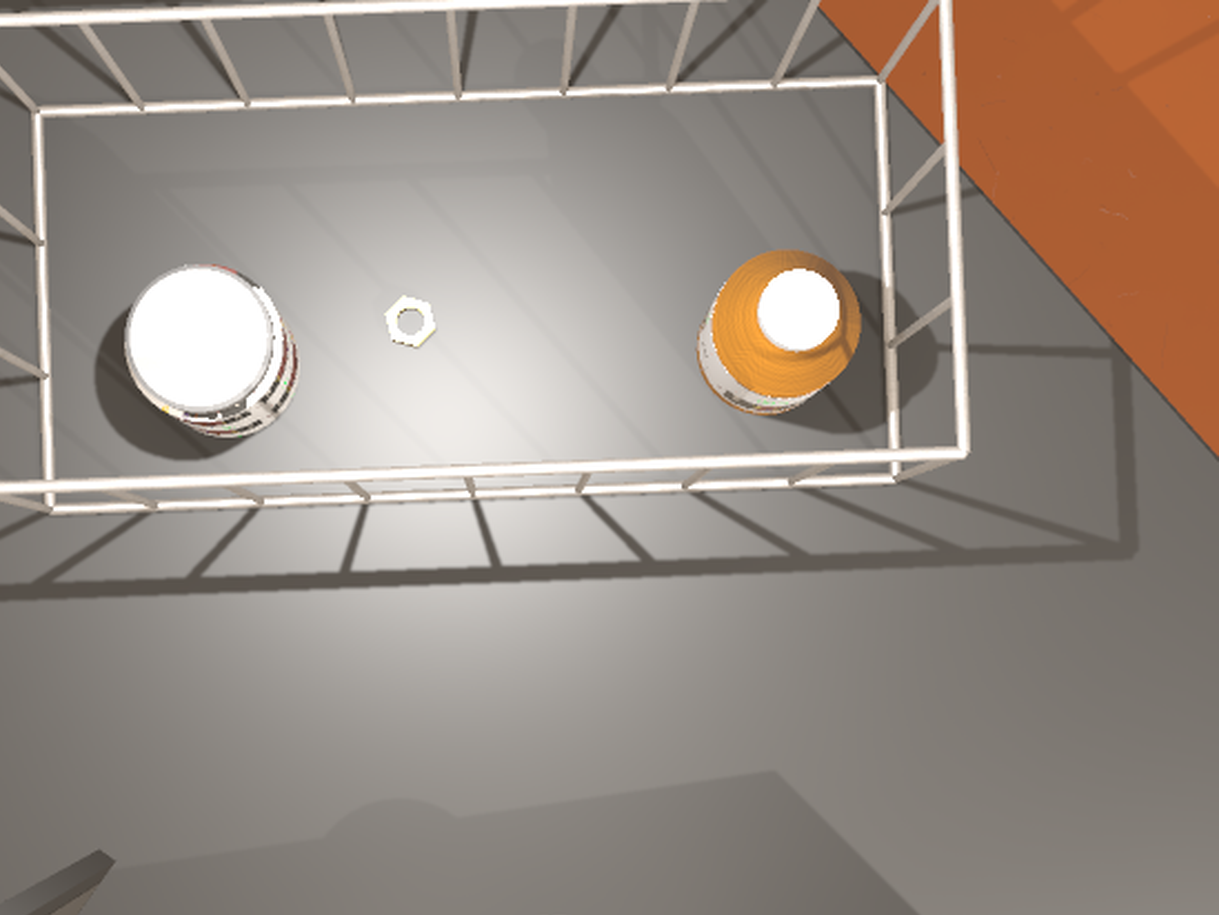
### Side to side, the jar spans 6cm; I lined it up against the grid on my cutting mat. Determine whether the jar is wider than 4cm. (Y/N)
Y.

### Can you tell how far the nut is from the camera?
The camera sees the nut at a depth of 127cm.

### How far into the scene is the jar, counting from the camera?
Measured from the camera, the jar is 115cm away.

